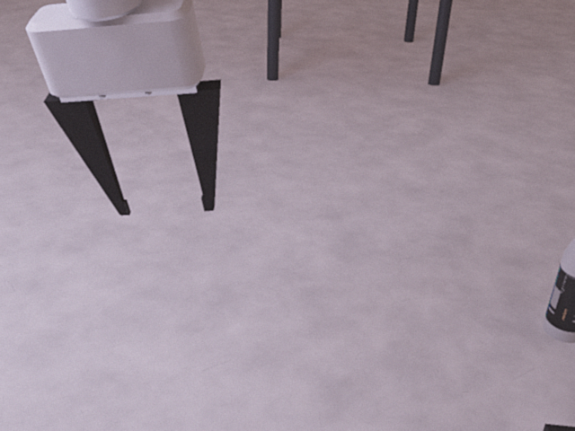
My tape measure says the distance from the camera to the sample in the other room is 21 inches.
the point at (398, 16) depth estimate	83 inches
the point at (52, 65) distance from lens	17 inches
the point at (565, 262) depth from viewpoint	27 inches
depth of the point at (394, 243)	35 inches
